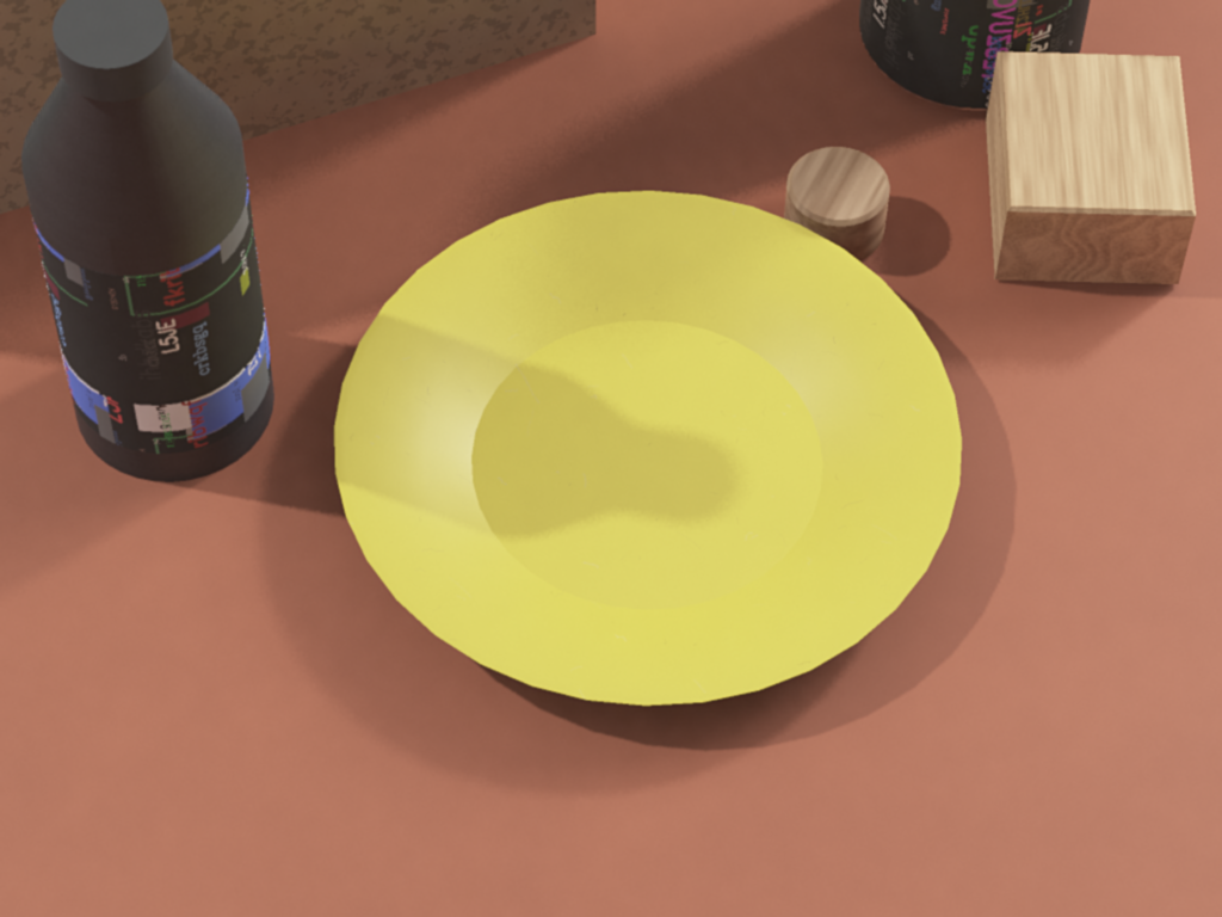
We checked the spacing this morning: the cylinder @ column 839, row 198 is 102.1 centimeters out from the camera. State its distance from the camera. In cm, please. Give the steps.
Depth ≈ 102.1 cm, as given
No estimate is needed, so the answer is 102.1 cm.
